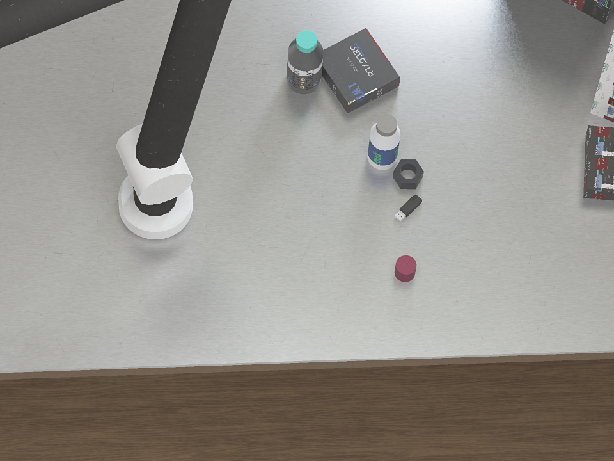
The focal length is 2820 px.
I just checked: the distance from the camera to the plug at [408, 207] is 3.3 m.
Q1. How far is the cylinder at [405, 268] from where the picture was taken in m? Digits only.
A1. 3.25

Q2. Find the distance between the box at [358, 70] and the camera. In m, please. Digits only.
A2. 3.35

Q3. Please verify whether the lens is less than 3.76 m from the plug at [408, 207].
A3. Yes

